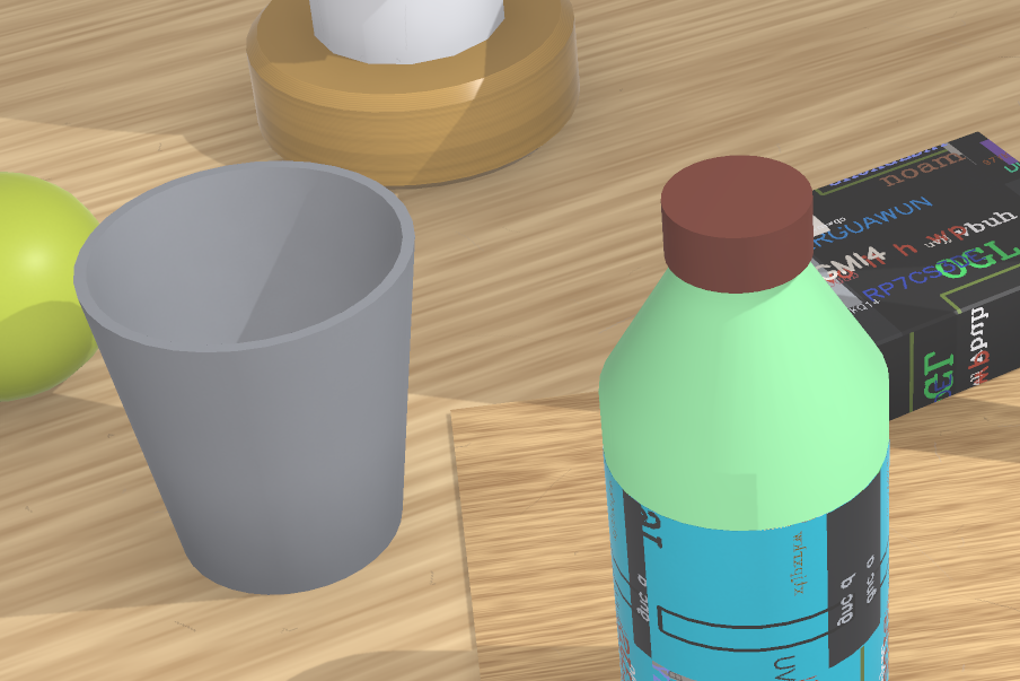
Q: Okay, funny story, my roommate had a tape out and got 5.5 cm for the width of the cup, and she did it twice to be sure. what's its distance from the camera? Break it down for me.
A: True size ~ 5.5 cm (given)
Edge pixels: (135, 431), (411, 314)
Size in the image = sqrt((411 - 135)**2 + (431 - 314)**2) = 300 px
Focal length ~ 2400 px
Distance = focal length * true size / size in the image = 2400 * 5.5 / 300 = 44.0 cm
